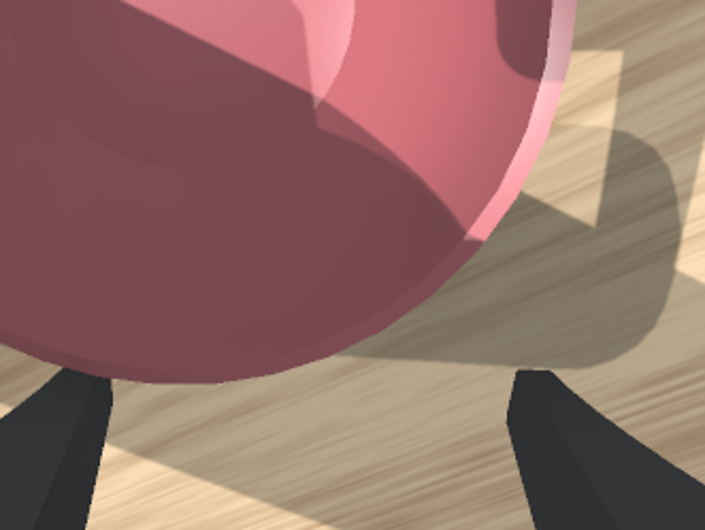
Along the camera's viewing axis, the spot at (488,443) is 190 millimeters out.
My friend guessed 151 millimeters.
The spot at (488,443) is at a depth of 190 millimeters.
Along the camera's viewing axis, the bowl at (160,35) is 139 millimeters out.
